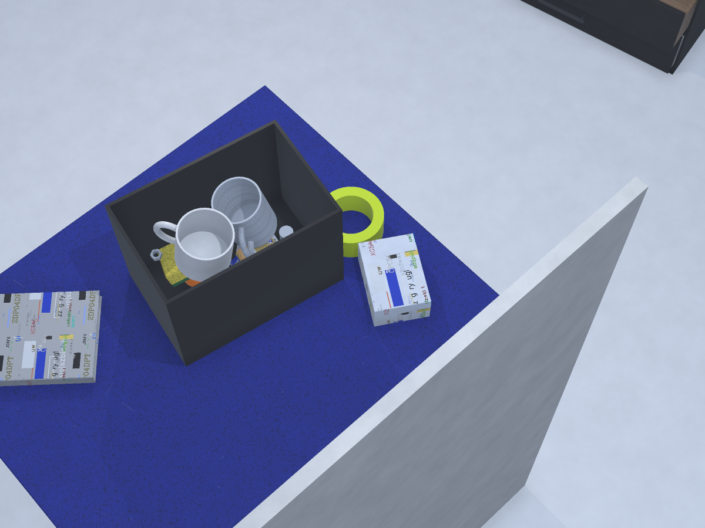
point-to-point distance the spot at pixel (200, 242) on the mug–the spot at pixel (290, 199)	24 centimetres
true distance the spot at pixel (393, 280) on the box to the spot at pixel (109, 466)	53 centimetres
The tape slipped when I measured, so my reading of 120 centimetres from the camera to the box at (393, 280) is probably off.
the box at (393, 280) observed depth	183 centimetres
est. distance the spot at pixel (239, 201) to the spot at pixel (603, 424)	108 centimetres
